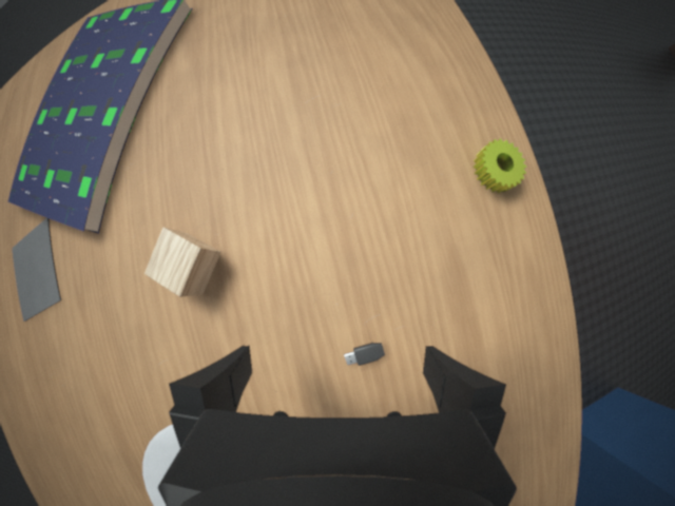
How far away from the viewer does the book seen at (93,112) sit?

20.9 cm.

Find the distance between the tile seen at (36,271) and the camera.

22.1 cm.

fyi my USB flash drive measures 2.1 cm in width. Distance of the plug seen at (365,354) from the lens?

19.9 cm.

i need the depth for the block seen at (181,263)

18.1 cm.

